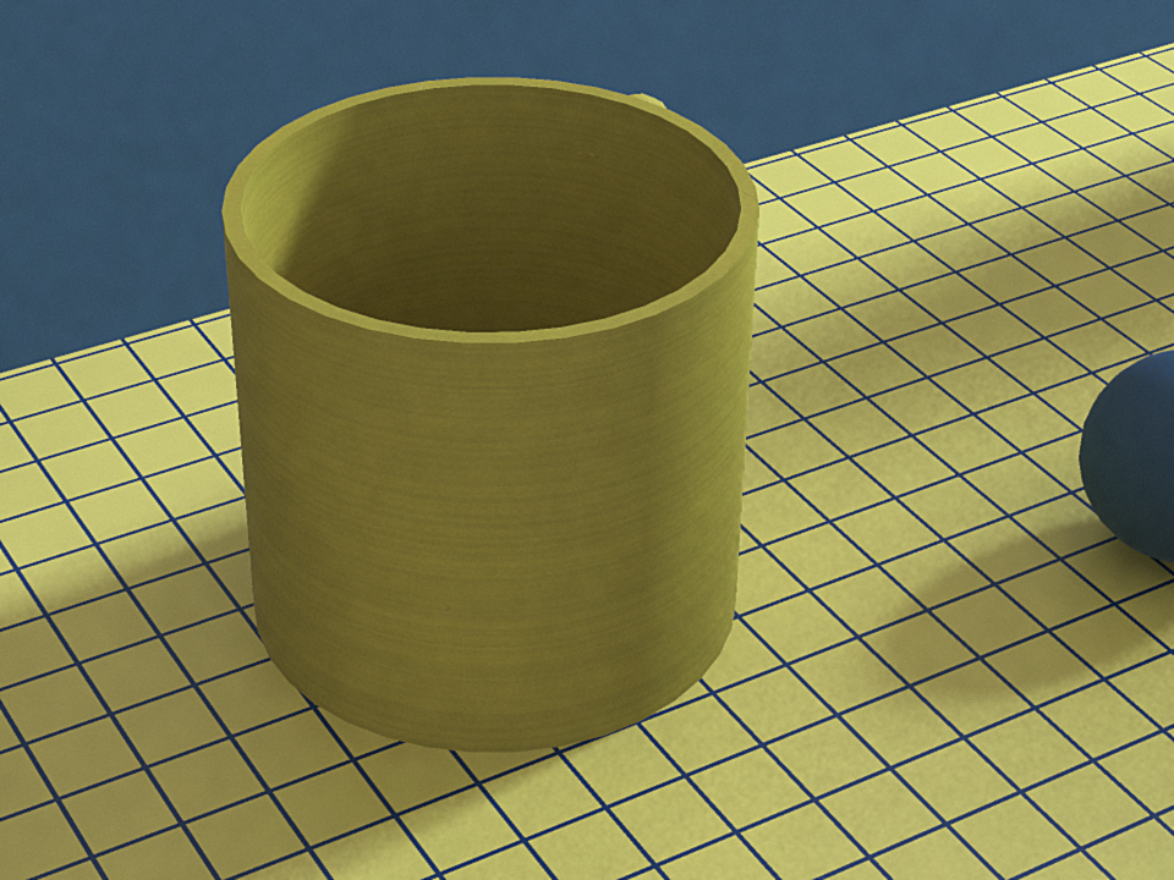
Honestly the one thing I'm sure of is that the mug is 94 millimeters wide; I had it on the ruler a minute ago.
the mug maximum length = 132 millimeters
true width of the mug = 94 millimeters
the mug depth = 431 millimeters
